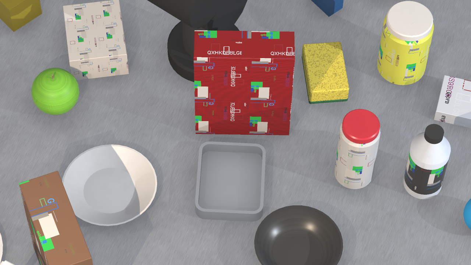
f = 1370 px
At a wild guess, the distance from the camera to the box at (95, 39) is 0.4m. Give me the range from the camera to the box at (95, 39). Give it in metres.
Depth: 2.4m.
